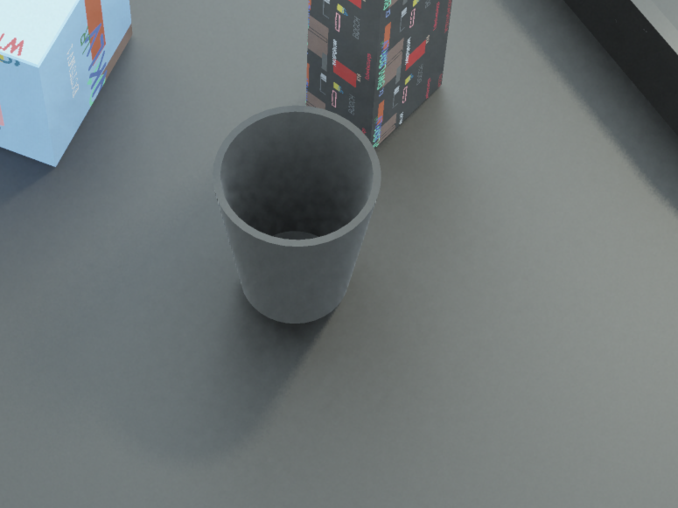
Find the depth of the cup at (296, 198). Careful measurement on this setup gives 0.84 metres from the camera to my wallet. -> 0.818 metres
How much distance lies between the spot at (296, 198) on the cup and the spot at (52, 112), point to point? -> 0.109 metres
